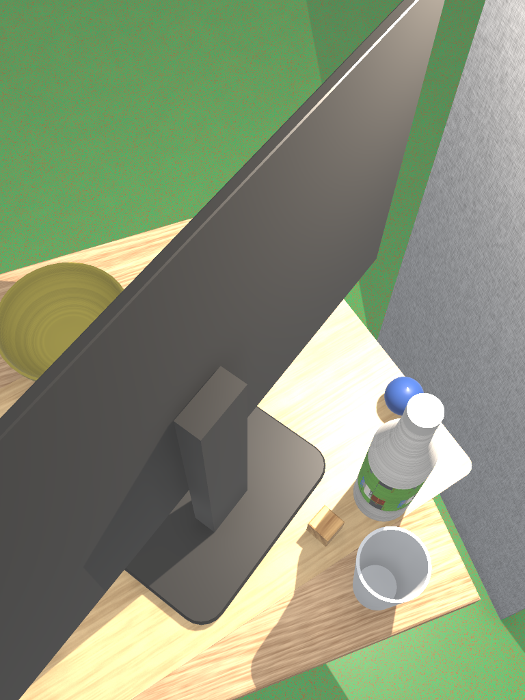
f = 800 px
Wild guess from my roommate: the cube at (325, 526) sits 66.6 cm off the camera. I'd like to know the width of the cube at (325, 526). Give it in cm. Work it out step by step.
Depth ~ 79.6 cm
Opposite edges: (314, 516), (336, 535)
Size in the image = sqrt((336 - 314)**2 + (535 - 516)**2) = 29 px
Actual size = depth * size in the image / focal length = 79.6 * 29 / 800 = 2.9 cm
